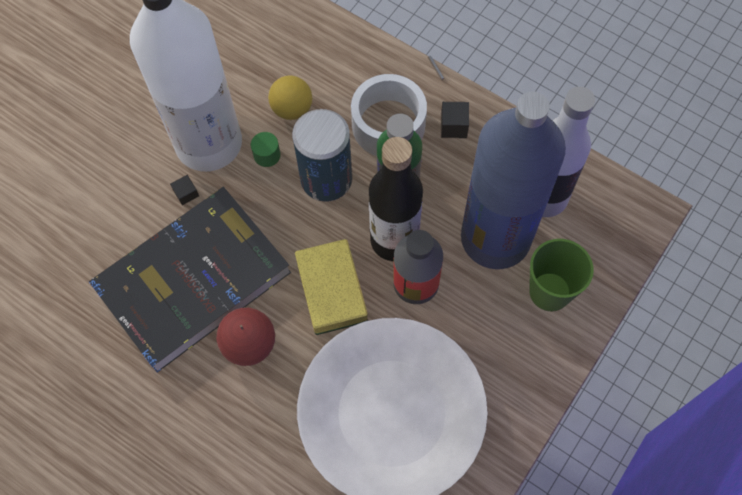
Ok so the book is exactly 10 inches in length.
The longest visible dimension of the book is 10 inches.
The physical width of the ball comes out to 3 inches.
